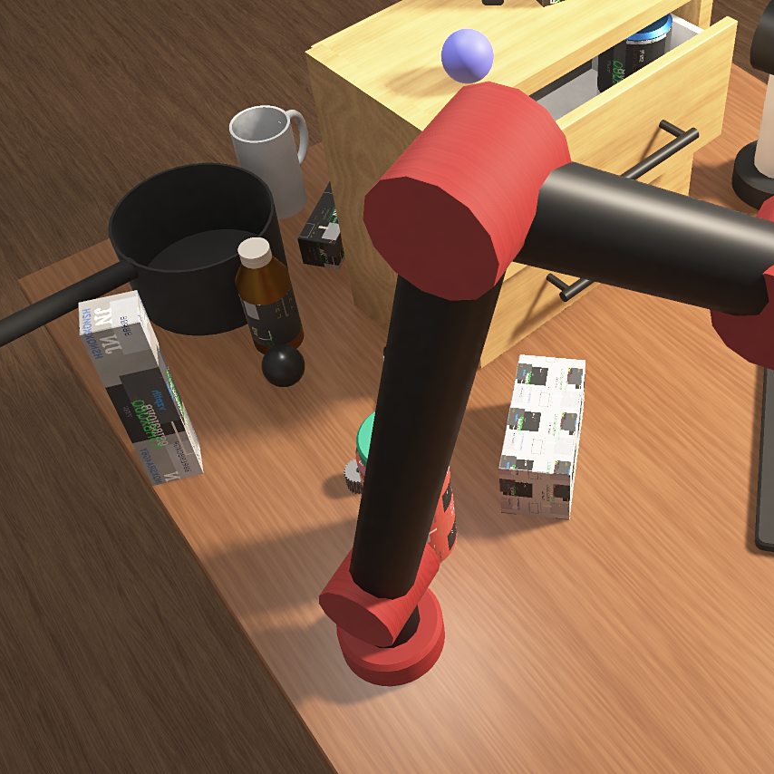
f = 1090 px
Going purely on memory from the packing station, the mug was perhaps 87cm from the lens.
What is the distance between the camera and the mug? About 119.2cm.
